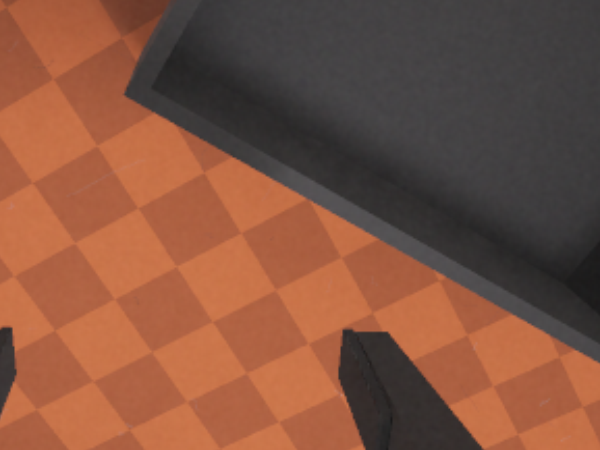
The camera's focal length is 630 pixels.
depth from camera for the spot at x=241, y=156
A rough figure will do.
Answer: I'd say 0.17 m.
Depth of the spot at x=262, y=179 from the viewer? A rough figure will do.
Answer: Its depth is about 0.25 m.
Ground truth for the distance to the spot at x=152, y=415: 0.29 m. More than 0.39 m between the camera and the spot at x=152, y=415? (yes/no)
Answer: No
